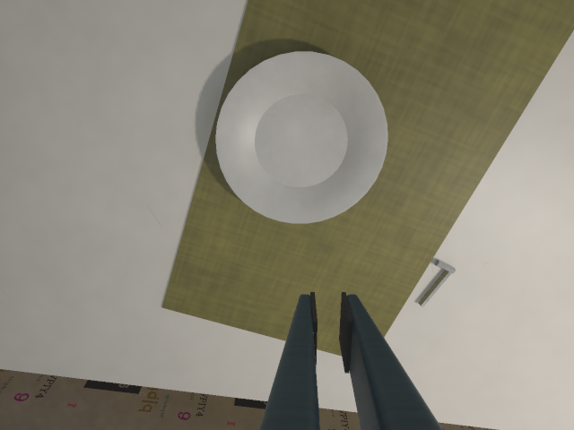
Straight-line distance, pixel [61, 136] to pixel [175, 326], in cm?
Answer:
24.2 cm.
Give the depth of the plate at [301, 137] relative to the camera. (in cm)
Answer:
32.7 cm.
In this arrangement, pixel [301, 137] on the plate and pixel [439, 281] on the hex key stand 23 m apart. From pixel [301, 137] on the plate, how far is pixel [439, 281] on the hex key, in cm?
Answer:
That 23 m doesn't fit this picture. I'd estimate 22.9 cm.
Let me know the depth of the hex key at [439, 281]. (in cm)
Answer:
39.6 cm.
